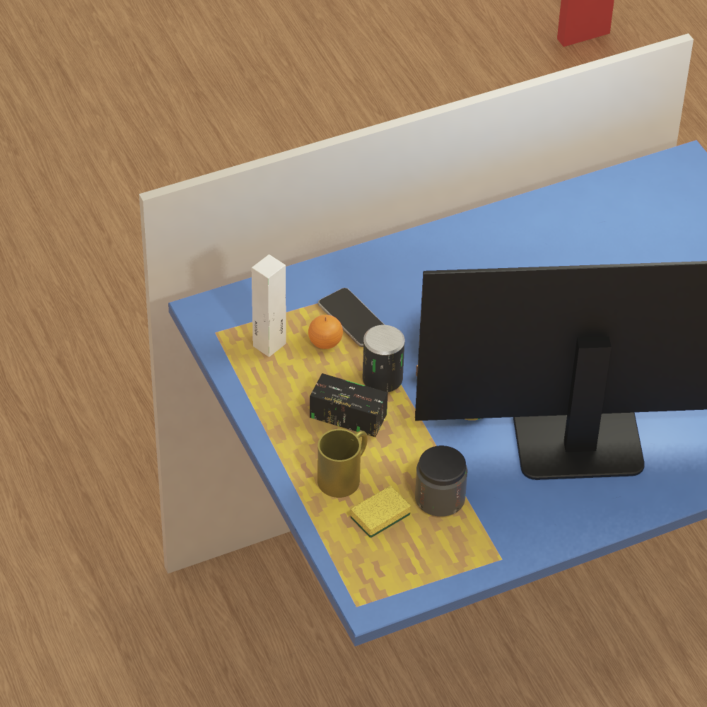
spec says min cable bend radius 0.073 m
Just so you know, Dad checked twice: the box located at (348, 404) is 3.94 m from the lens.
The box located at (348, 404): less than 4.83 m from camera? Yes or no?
Yes
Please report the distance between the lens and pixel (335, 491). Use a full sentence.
Relative to the camera, pixel (335, 491) sits at a depth of 3.86 m.
